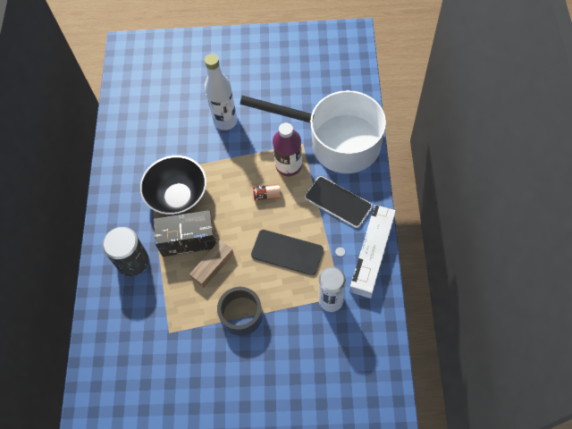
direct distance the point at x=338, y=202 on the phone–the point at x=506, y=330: 0.46 m
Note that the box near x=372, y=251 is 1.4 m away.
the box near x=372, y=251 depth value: 1.4 m
